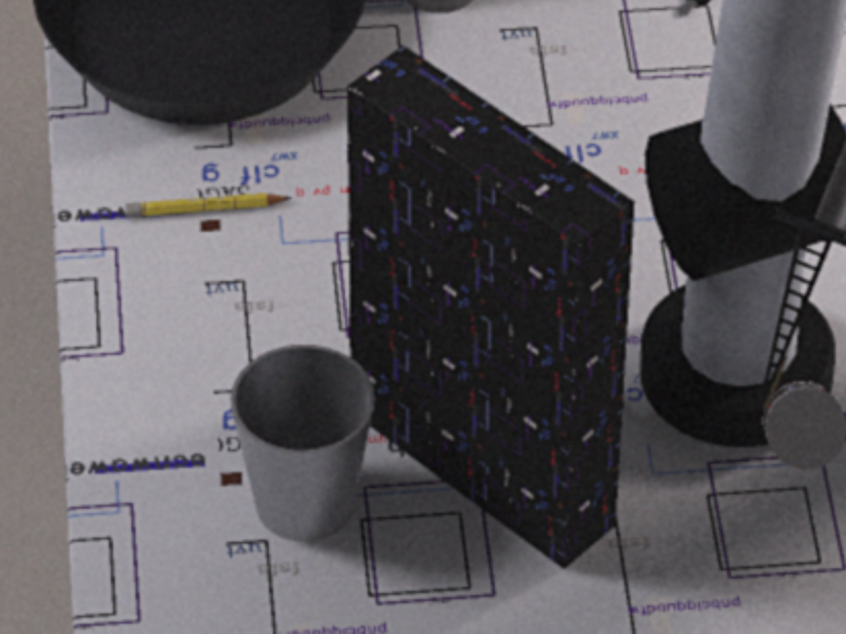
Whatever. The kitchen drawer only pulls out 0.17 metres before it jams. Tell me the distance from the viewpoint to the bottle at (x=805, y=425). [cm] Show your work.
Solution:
Physical span ≈ 4.4 cm
Endpoints: (771, 442), (841, 407)
Apparent span = sqrt((841 - 771)^2 + (442 - 407)^2) = 78 px
Focal length ≈ 4300 px
Distance = focal length * physical span / apparent span = 4300 * 4.4 / 78 = 242.6 cm
